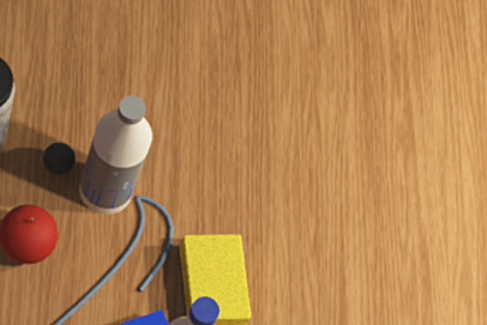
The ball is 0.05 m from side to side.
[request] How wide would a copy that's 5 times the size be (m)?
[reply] It works out to 0.25 m.
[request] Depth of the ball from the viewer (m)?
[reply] 2.93 m.
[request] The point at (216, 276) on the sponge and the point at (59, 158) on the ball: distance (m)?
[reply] I get 0.31 m.
